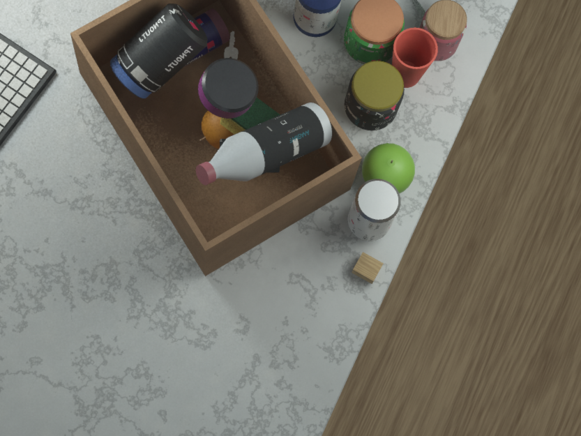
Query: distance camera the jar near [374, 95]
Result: 2.16 m
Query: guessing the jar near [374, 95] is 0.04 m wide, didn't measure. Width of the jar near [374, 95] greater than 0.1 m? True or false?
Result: false
